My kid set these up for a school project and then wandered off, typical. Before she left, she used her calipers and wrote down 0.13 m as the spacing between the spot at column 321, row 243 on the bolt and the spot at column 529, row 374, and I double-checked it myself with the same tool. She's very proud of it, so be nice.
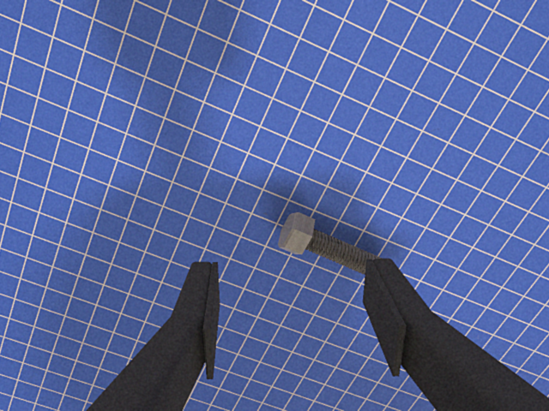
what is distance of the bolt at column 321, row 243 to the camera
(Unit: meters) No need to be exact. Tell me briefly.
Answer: The depth is 0.18 m.
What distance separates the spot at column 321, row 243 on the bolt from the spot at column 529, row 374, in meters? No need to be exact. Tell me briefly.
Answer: It's 0.13 m.
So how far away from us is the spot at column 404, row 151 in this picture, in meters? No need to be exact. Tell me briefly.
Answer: That's 0.18 m.
